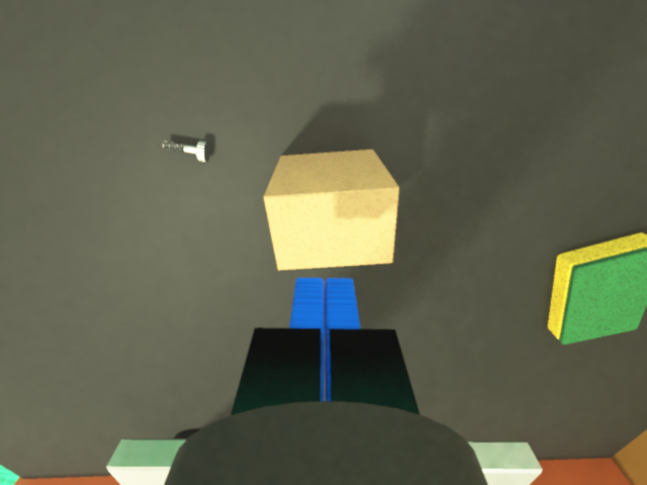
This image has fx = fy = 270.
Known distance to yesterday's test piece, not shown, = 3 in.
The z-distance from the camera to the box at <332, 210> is 6 in.
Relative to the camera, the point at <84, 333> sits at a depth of 12 in.
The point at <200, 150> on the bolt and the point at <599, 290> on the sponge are 14 in apart.
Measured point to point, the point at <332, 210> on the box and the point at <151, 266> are 8 in apart.
